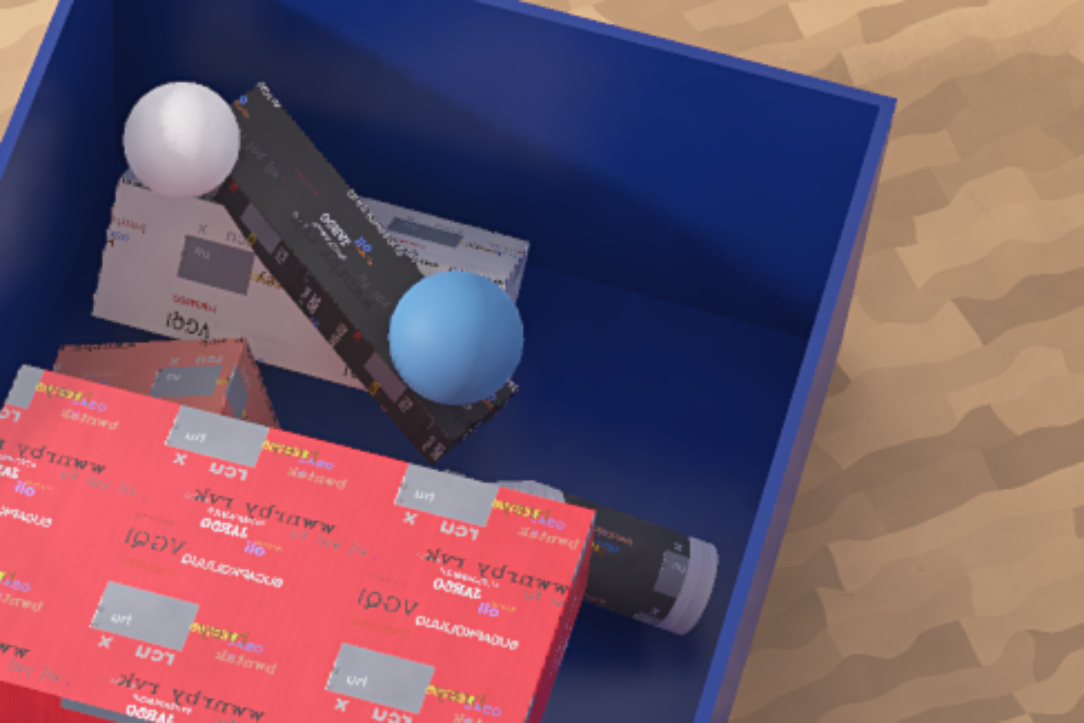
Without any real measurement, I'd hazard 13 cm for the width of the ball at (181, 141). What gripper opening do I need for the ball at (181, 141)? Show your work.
Depth: about 237.2 cm
Endpoints: (125, 140), (239, 140)
Size in the image = 239 - 125 = 114 px
Focal length: about 4880 px
True size = depth * size in the image / focal length = 237.2 * 114 / 4880 = 5.5 cm
